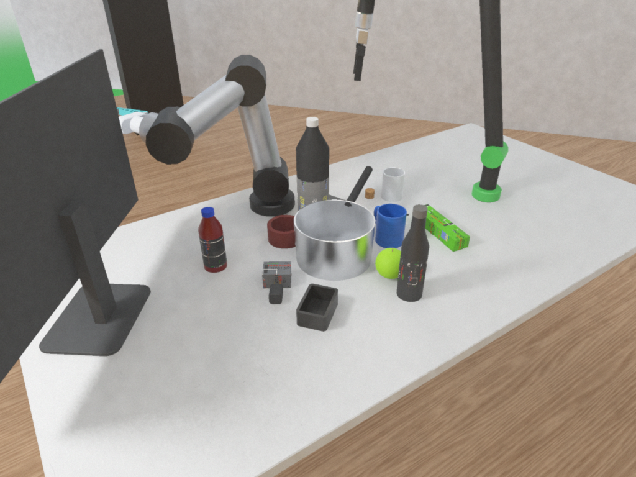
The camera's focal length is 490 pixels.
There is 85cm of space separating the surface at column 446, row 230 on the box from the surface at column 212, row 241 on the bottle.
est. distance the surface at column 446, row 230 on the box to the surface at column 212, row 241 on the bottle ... 85cm.
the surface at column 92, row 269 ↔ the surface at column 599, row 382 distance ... 271.7cm.
